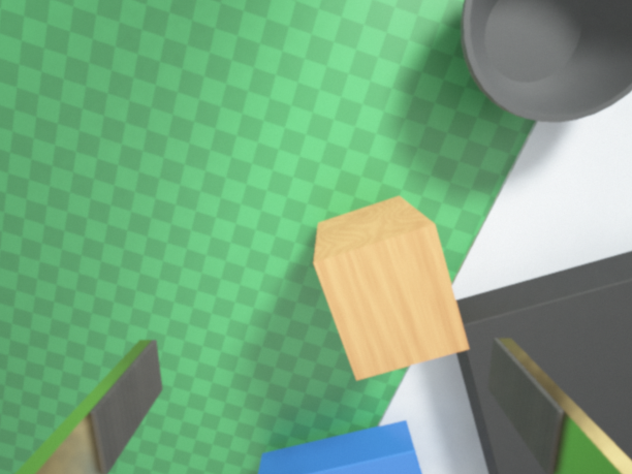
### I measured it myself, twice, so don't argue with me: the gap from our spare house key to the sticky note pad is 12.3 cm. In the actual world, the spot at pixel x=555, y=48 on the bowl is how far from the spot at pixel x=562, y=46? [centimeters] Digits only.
0.4

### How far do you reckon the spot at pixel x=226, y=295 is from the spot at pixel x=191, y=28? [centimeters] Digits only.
16.9

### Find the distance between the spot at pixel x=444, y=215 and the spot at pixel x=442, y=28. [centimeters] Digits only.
11

